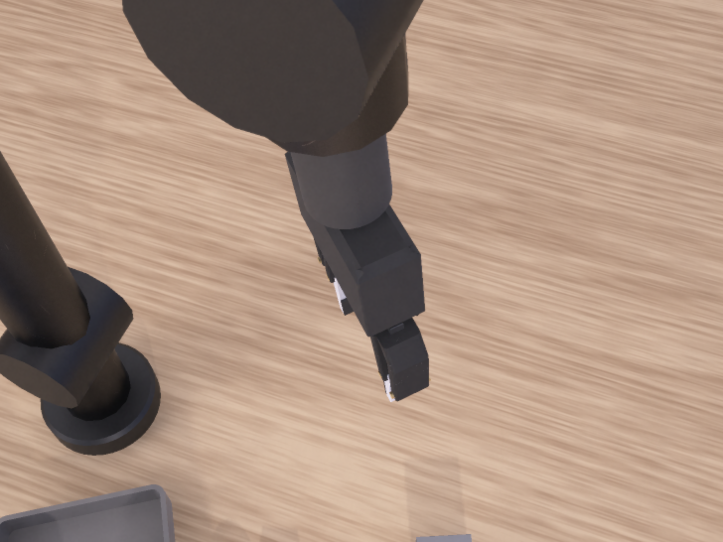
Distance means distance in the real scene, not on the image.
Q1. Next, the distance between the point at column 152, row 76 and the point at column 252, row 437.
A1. 56.4 cm.

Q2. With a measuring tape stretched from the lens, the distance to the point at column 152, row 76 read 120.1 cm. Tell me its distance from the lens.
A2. 120.1 cm.

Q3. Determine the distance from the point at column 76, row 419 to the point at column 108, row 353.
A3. 12 cm.

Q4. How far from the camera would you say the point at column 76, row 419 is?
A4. 88.4 cm.

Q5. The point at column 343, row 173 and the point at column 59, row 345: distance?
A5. 46.9 cm.

